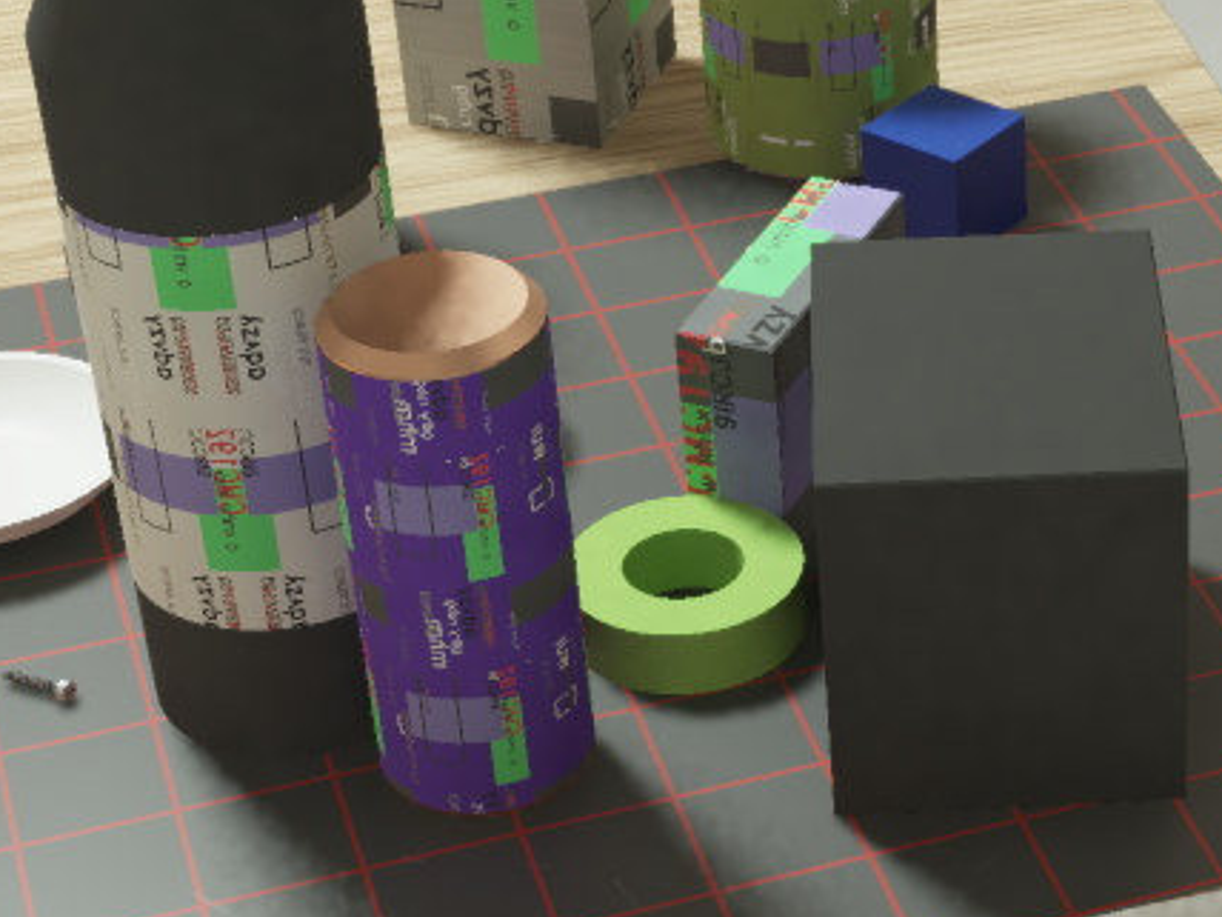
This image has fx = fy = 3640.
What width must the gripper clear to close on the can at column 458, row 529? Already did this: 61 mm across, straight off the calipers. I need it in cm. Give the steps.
Actual span: about 6.1 cm (given)
Answer: 6.1 cm
